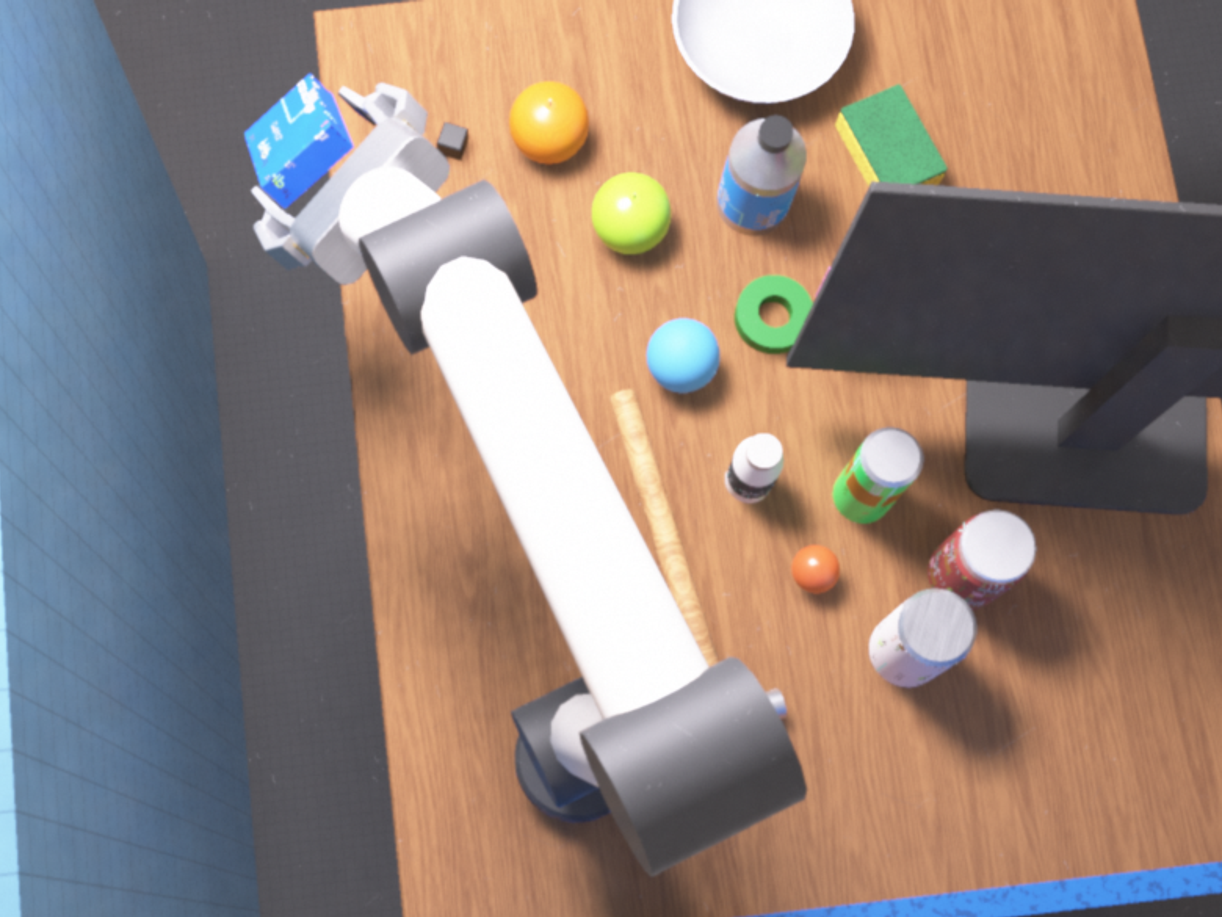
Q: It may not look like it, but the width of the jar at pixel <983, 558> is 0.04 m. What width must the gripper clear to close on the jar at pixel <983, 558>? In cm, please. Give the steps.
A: Actual span = 4.0 cm (given)
No estimate is needed, so the answer is 4.0 cm.
